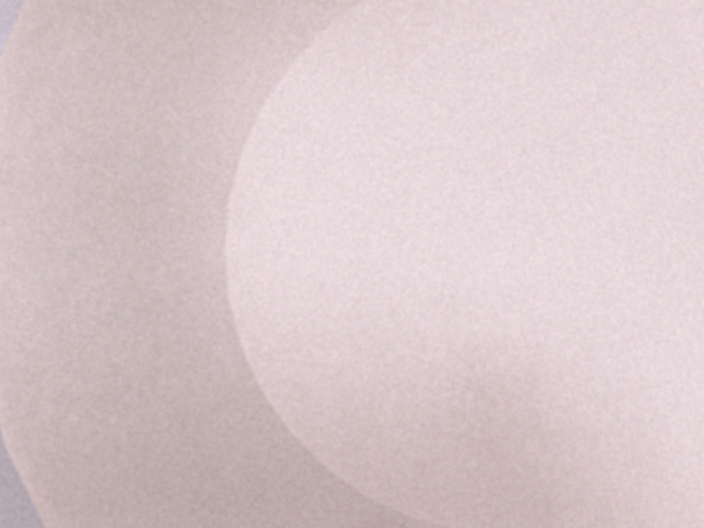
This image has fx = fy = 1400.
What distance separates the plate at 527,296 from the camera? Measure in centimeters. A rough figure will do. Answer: 22
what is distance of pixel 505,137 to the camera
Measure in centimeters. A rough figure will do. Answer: 21
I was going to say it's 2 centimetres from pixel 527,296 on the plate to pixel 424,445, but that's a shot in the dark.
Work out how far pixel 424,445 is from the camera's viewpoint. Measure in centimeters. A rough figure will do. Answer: 22
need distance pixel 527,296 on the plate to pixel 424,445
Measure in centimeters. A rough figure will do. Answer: 3
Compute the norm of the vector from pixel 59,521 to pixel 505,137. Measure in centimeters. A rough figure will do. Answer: 9
